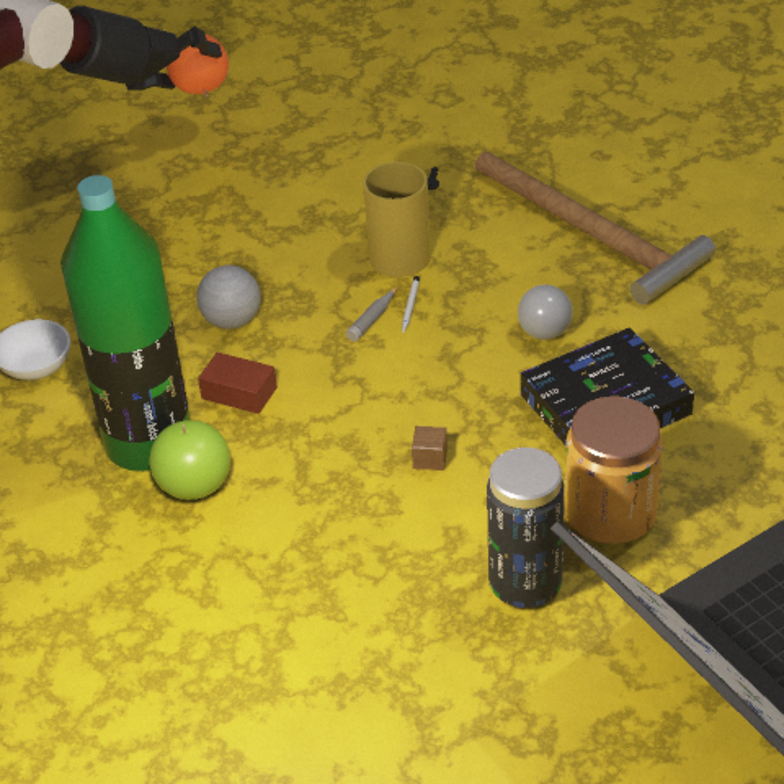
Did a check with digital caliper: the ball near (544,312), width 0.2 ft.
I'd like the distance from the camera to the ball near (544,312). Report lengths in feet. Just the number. 6.4
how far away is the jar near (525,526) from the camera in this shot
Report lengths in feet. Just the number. 5.3
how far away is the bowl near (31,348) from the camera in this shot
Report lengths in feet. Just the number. 6.6
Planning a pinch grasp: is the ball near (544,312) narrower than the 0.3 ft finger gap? yes
